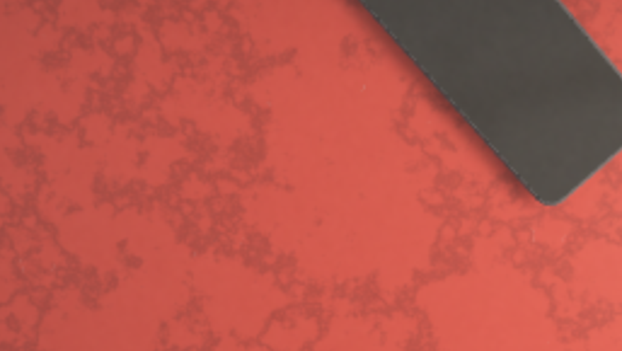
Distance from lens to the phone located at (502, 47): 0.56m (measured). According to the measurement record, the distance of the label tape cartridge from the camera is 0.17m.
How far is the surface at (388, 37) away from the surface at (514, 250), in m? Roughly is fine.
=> It comes to 0.17m.
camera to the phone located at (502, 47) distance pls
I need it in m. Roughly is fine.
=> According to the information above, 0.56m.
